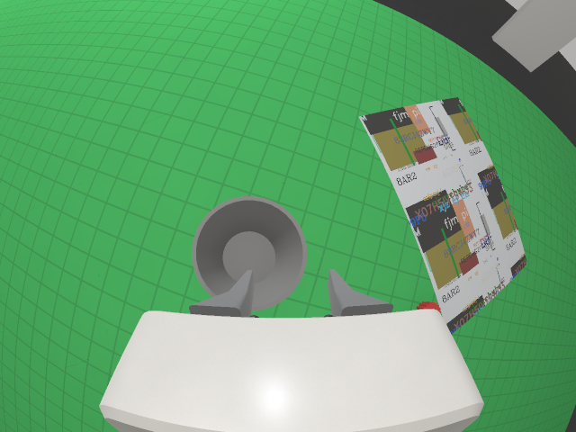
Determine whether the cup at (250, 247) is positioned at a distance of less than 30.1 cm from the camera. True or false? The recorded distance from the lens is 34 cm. false
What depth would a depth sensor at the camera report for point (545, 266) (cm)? 42.8 cm
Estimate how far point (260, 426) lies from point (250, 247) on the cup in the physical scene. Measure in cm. 25.8 cm
